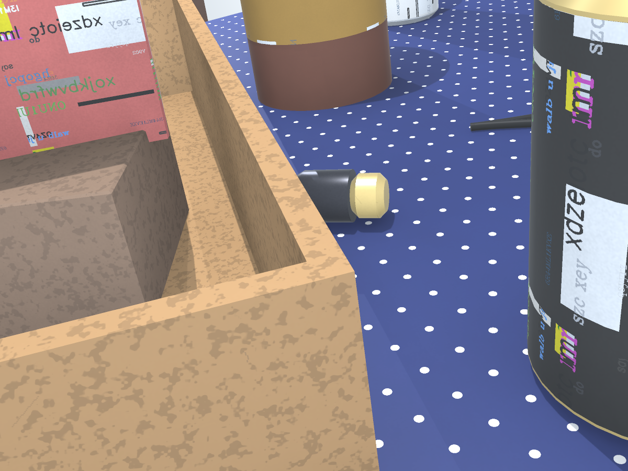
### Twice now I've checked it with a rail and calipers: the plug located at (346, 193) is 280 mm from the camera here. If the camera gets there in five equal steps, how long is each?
56 mm

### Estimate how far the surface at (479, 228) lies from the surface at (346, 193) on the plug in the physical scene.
~54 mm

